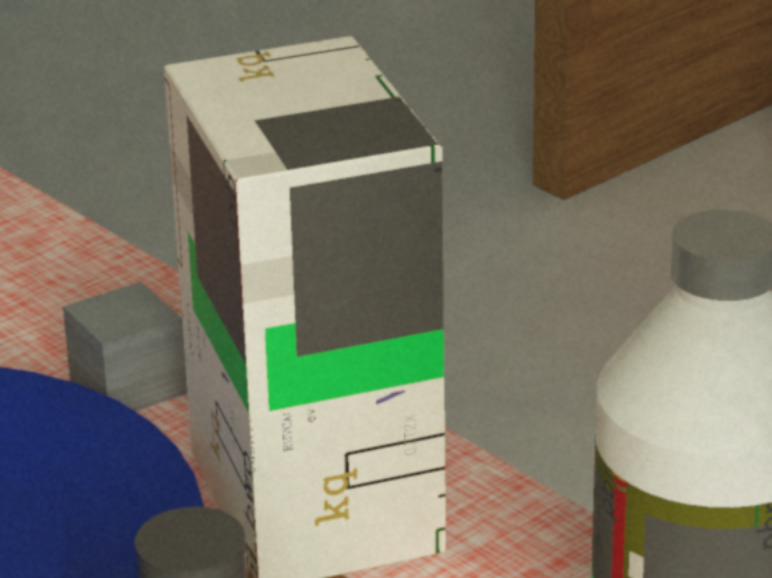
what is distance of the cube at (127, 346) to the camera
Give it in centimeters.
92.3
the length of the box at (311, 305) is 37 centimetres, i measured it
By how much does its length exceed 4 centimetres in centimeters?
33
